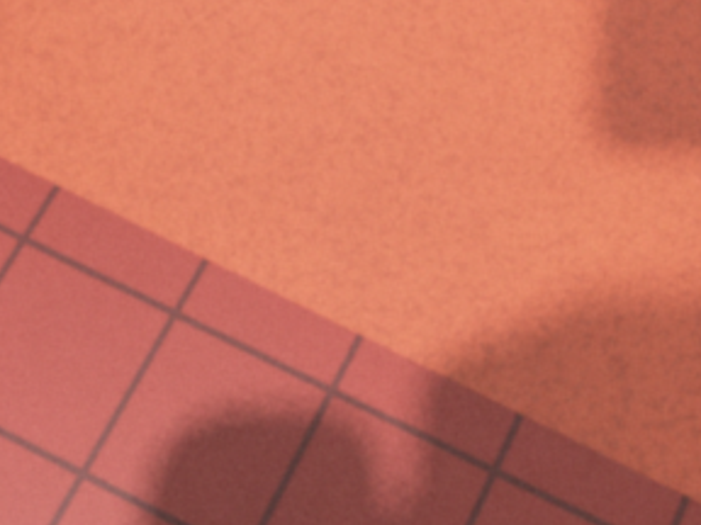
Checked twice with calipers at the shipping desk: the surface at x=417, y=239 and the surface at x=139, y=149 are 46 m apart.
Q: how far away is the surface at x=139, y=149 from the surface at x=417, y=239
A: 46 m can't be right. It looks like about 46 mm.
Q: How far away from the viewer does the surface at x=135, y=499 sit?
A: Close to 125 mm.
